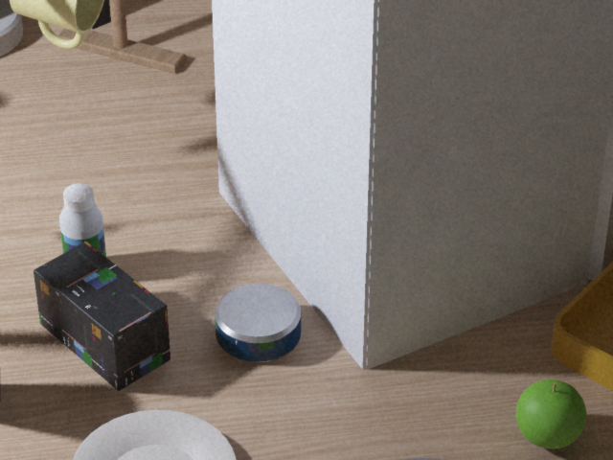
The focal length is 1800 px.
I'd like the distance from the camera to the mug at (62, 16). 6.1 feet
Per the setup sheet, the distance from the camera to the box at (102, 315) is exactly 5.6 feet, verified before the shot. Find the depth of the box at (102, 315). 5.6 feet
